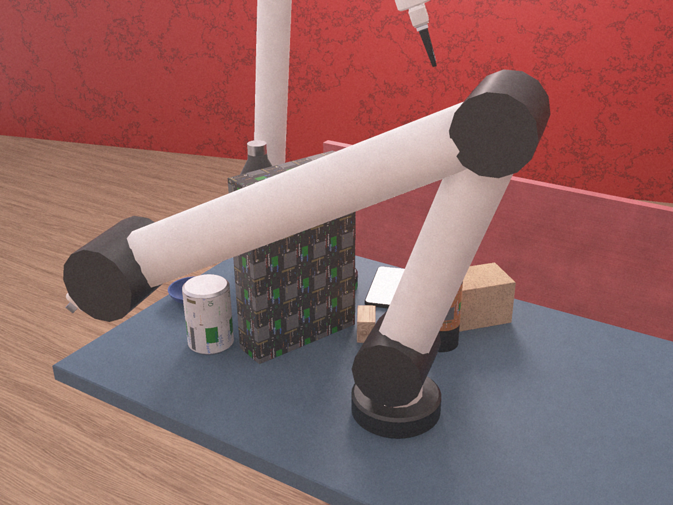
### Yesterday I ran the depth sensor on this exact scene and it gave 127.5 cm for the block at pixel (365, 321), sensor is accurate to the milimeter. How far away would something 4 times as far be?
510 cm

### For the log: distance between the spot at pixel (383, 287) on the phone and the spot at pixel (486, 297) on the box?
Approximately 21.1 cm

